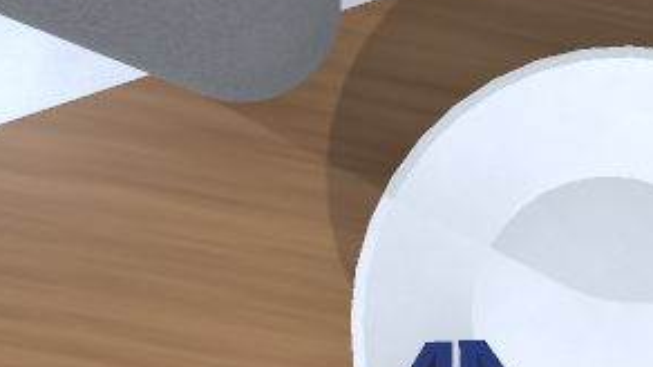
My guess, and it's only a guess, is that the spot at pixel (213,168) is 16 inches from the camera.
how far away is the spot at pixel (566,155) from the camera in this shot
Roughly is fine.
The depth is 7 inches.
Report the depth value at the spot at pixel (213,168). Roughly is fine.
I'd say 8 inches.
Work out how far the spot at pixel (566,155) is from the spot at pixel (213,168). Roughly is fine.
Roughly 4 inches.
